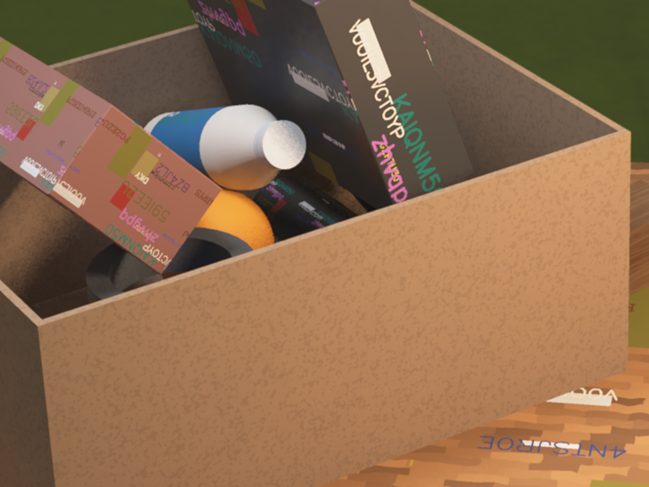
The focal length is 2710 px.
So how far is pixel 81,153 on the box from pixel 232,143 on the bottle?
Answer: 15 centimetres.
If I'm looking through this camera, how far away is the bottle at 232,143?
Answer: 170 centimetres.
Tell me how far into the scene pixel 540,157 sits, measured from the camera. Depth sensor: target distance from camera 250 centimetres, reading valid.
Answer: 250 centimetres.
